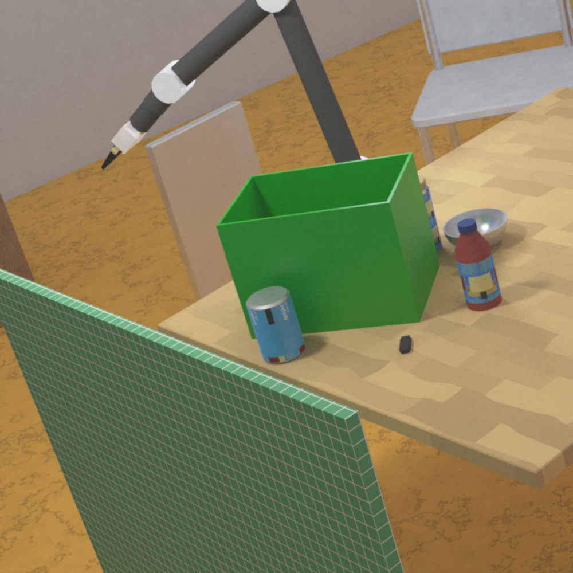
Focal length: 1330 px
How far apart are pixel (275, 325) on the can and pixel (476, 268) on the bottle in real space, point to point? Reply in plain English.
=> 33 cm
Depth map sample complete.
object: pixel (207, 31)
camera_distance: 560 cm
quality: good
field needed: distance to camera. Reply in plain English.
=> It's 560 cm away.
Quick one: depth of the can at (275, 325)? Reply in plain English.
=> The depth is 214 cm.
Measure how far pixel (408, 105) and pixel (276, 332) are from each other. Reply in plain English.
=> Straight line: 308 cm.
